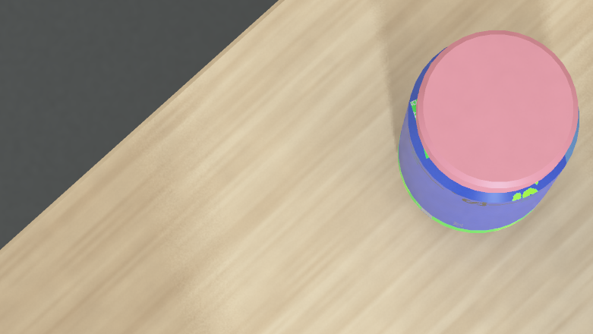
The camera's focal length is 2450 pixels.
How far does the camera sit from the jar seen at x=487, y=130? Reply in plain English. Maybe 34.3 inches.
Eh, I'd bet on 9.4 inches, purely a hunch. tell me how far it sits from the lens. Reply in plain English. About 34.3 inches.
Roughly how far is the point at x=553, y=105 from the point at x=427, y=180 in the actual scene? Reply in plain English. Just about 2.4 inches.
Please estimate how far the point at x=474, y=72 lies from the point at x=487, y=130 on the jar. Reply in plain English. About 0.9 inches.
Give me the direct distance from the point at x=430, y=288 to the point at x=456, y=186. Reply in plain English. They're about 3.7 inches apart.
